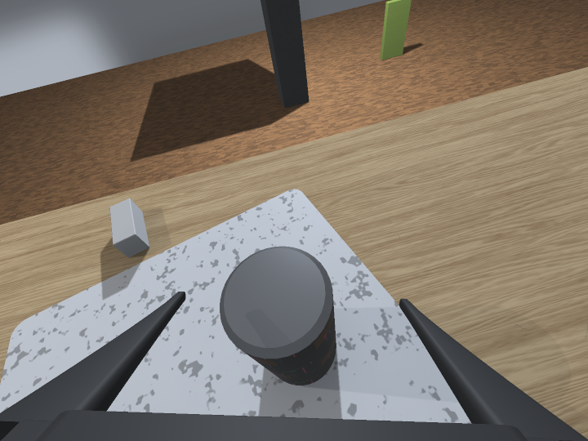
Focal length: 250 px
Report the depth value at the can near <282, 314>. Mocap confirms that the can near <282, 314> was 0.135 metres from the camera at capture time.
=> 0.135 metres
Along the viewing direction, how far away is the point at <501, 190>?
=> 0.315 metres
